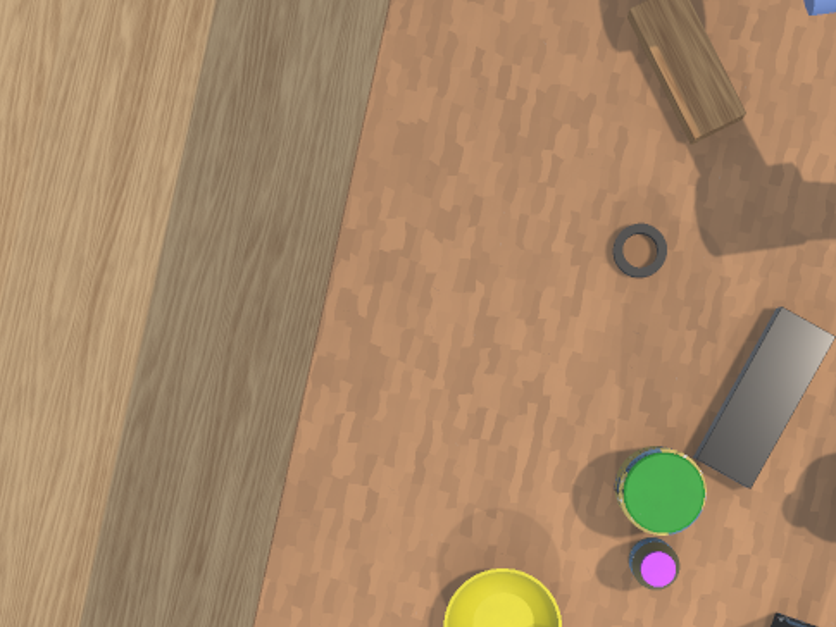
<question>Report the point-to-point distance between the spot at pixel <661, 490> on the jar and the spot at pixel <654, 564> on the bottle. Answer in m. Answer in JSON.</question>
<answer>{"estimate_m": 0.07}</answer>
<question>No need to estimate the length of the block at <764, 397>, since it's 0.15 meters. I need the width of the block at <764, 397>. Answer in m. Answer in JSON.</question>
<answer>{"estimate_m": 0.06}</answer>
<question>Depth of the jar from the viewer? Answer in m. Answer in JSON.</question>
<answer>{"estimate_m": 1.53}</answer>
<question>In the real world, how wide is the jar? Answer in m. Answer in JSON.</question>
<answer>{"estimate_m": 0.08}</answer>
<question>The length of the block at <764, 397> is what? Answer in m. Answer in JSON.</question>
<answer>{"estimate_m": 0.15}</answer>
